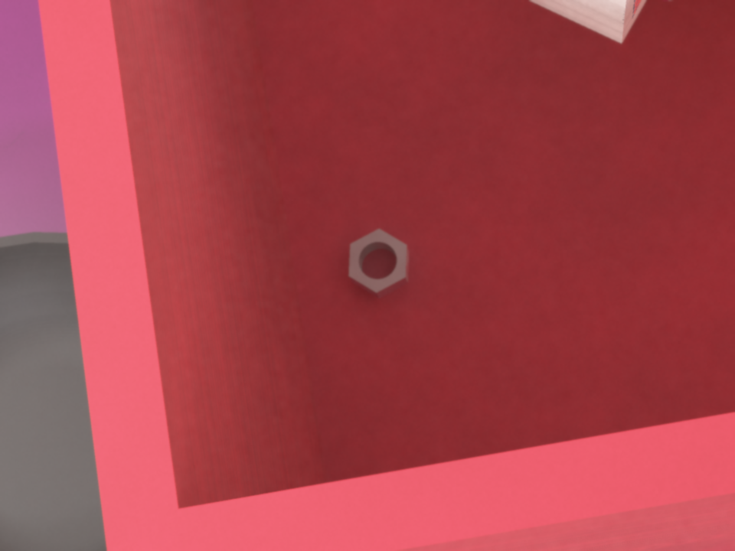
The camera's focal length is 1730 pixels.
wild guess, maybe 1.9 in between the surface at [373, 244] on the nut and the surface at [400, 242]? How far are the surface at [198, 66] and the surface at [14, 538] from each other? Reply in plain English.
The segment joining the surface at [198, 66] and the surface at [14, 538] has a length of 6.9 in.
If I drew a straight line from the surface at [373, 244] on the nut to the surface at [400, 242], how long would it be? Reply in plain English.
The Euclidean distance from the surface at [373, 244] on the nut to the surface at [400, 242] measures 0.3 in.
